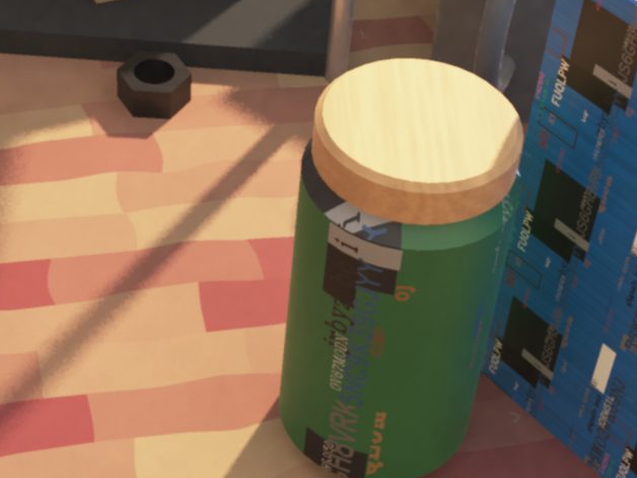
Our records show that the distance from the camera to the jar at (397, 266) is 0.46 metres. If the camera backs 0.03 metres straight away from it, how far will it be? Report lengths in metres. 0.49 metres
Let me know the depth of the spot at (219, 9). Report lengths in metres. About 0.72 metres
